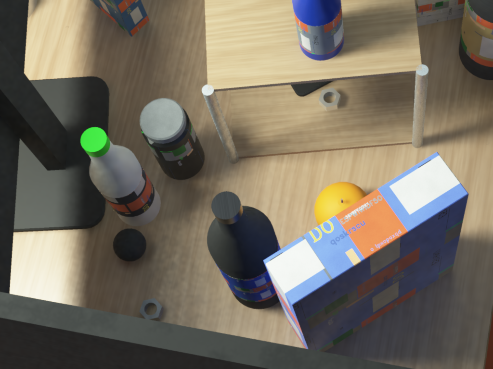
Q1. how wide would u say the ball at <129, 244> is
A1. 41 mm

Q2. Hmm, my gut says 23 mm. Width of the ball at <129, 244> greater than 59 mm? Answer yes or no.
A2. no

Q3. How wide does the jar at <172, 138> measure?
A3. 59 mm

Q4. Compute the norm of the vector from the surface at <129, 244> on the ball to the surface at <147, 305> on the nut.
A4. 80 mm

